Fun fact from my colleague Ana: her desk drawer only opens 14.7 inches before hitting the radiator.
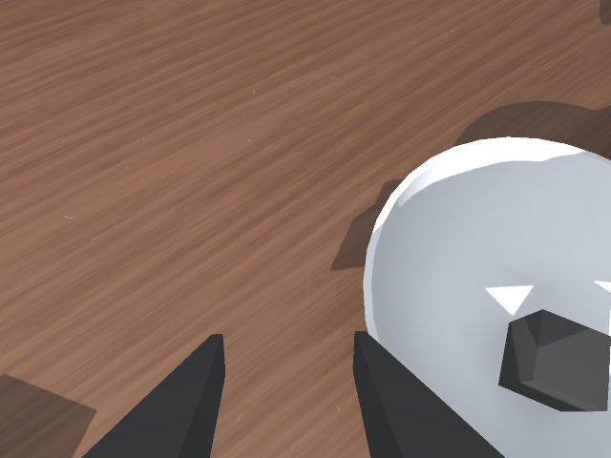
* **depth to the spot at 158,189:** 8.3 inches
